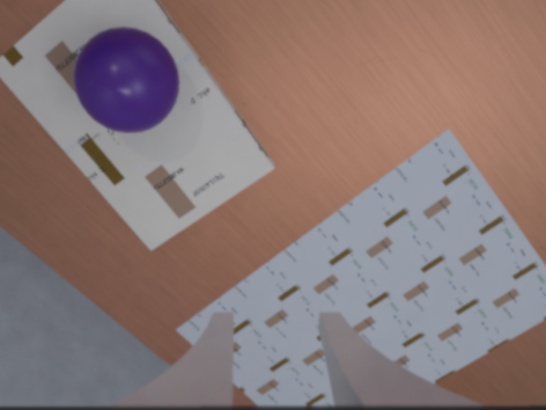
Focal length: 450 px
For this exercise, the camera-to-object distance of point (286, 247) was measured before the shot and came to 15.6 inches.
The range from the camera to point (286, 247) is 15.6 inches.
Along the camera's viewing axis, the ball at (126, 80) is 10.1 inches out.
